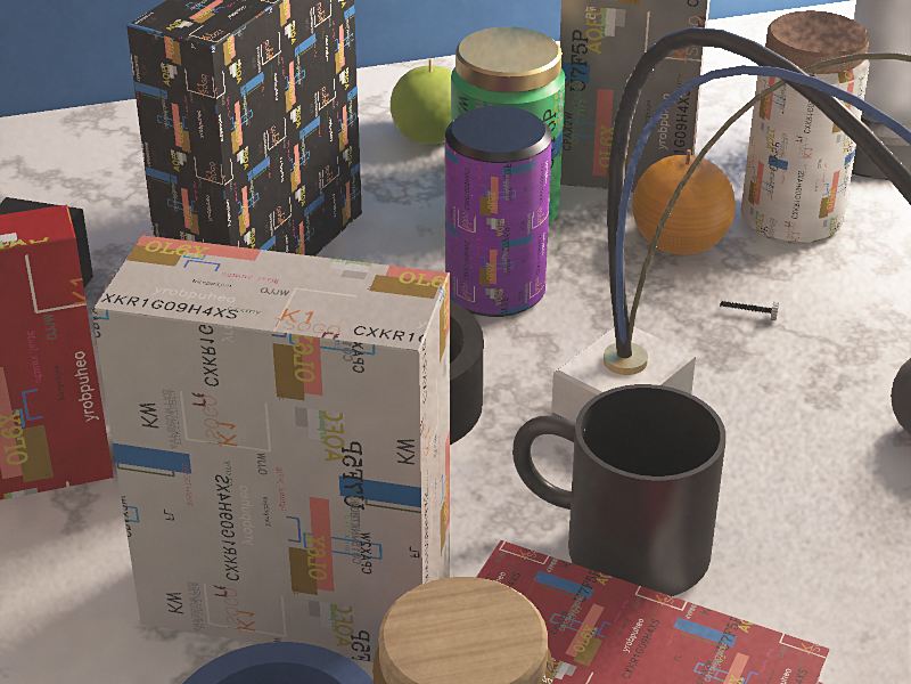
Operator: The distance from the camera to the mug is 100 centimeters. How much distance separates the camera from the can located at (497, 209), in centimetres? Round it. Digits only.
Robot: 122
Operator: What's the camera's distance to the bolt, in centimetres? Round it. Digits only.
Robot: 128
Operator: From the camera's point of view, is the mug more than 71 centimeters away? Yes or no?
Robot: Yes
